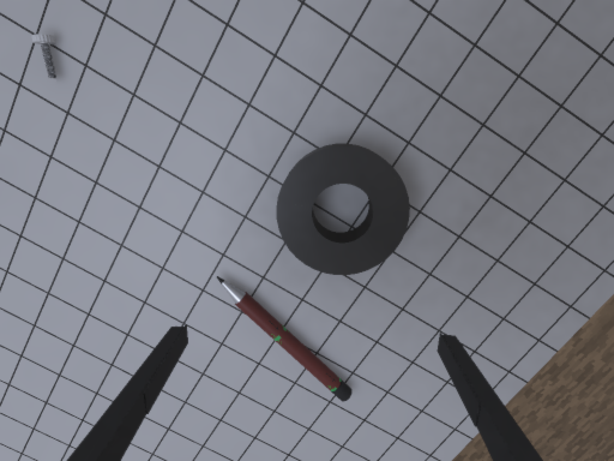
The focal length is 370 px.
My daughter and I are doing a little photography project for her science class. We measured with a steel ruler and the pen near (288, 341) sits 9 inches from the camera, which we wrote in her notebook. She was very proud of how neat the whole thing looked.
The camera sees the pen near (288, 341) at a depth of 9 inches.
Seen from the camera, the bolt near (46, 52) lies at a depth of 7.4 inches.
